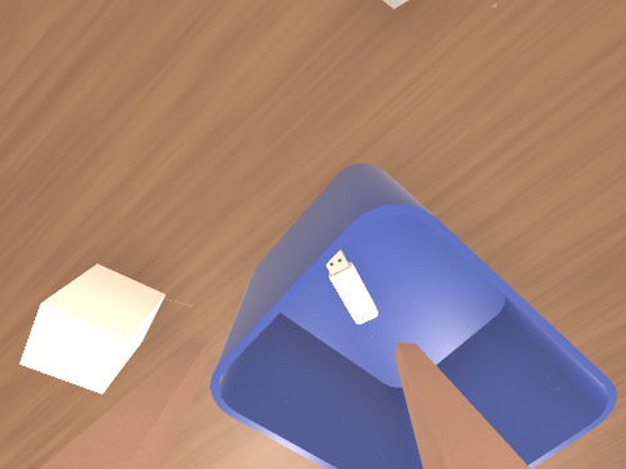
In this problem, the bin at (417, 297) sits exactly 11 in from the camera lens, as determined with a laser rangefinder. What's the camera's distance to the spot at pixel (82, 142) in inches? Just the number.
9.5
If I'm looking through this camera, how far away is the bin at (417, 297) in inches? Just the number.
11
